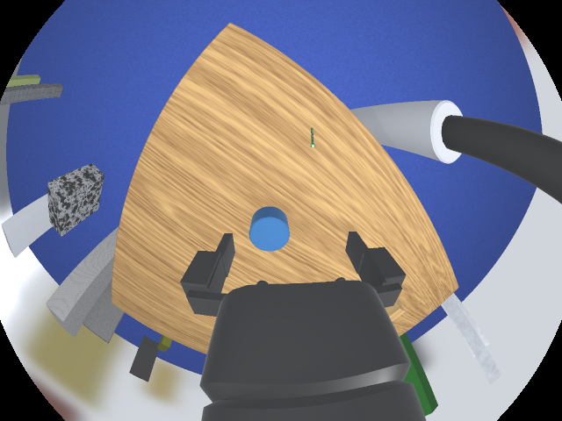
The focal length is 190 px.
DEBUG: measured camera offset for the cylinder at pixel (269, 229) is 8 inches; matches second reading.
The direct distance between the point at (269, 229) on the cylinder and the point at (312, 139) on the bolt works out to 4 inches.
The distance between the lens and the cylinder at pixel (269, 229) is 8 inches.
